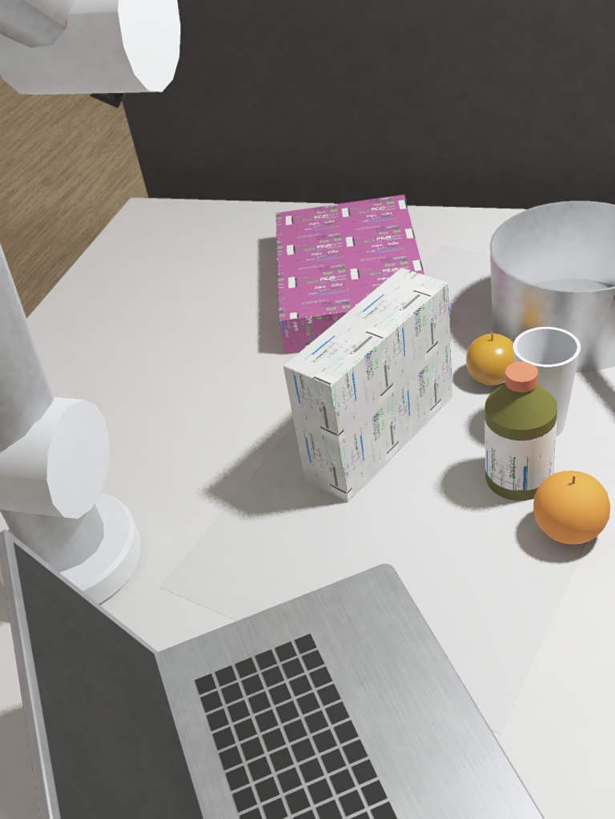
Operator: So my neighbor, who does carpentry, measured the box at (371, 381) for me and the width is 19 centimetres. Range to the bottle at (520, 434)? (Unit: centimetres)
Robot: 74.4
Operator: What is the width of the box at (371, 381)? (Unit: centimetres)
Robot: 19
